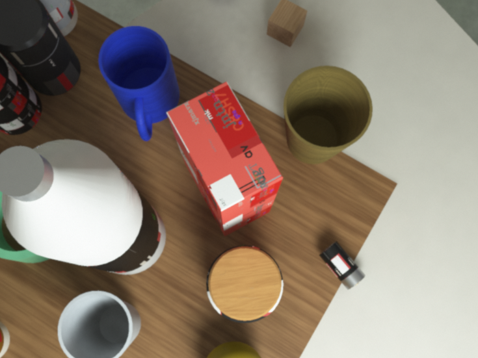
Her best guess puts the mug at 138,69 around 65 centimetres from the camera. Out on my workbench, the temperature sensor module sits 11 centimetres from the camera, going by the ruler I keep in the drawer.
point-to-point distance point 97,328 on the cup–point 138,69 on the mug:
31 centimetres
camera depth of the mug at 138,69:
64 centimetres
